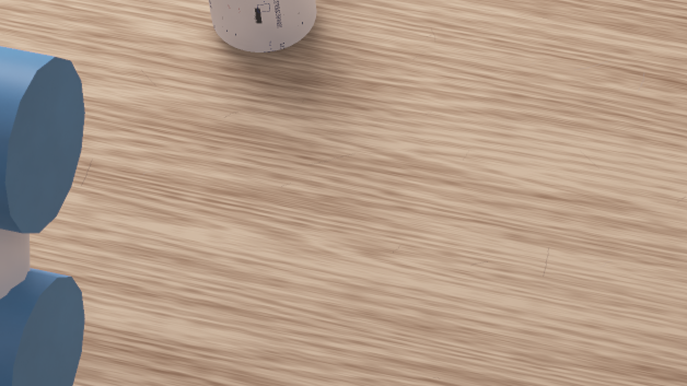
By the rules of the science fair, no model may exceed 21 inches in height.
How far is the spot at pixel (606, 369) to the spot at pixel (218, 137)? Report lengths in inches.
14.3 inches
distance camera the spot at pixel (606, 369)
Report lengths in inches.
46.8 inches
